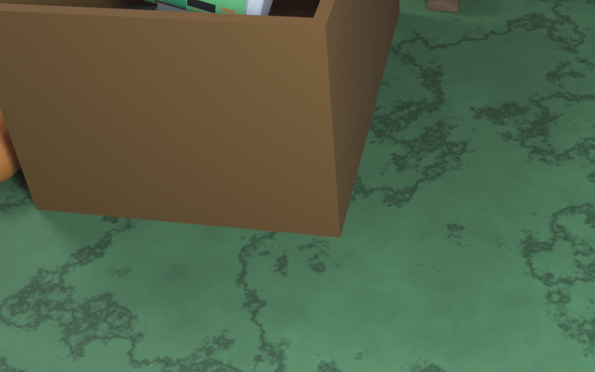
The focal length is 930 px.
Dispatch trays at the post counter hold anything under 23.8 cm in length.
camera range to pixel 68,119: 82 cm.
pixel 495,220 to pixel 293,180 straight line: 19.1 cm.
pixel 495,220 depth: 84.2 cm.
